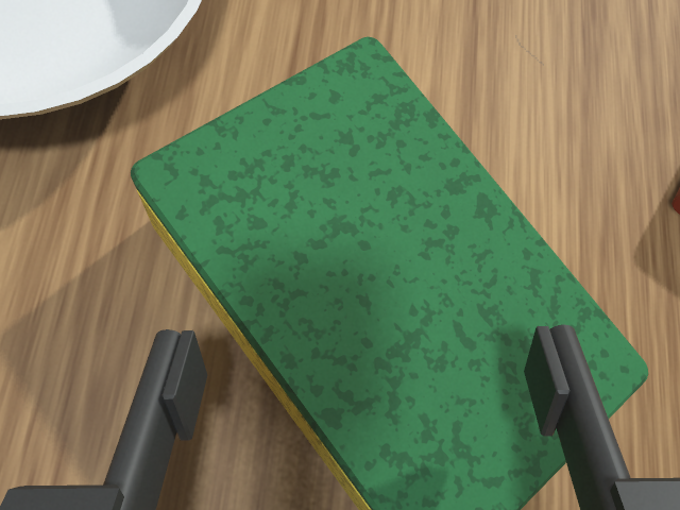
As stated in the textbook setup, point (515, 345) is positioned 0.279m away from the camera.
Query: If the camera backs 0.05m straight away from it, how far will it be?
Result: That comes to 0.329m.
